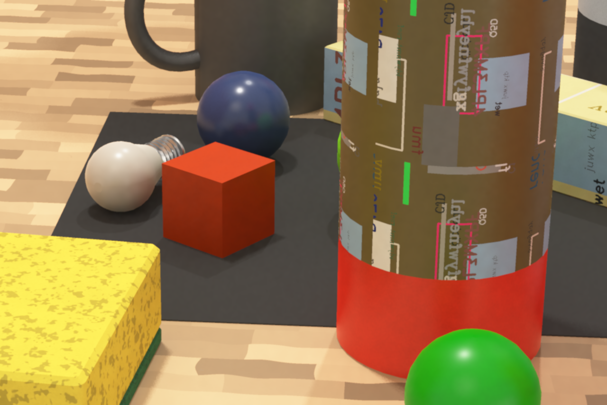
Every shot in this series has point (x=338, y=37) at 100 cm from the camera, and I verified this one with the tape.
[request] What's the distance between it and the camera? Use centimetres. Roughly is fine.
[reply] 100
